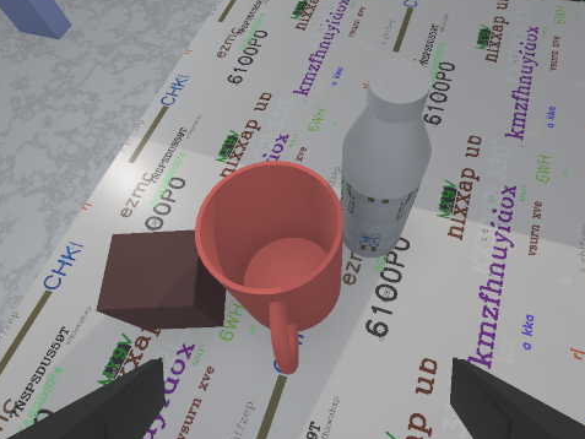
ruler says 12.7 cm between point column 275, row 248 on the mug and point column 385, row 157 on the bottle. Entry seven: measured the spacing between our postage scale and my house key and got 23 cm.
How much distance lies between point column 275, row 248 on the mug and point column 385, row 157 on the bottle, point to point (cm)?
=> It comes to 12.7 cm.
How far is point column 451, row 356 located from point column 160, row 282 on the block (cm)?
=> Straight line: 18.7 cm.
